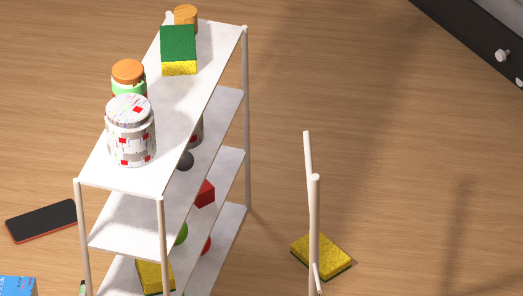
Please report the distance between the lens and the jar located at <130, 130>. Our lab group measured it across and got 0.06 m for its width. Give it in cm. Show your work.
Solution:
True span: about 6.0 cm, as given
Edges: (106, 131), (154, 128)
Span in the image = sqrt((154 - 106)^2 + (131 - 128)^2) = 48 px
Focal length: about 1680 px
Depth = focal length * true span / span in the image = 1680 * 6.0 / 48 = 210.0 cm
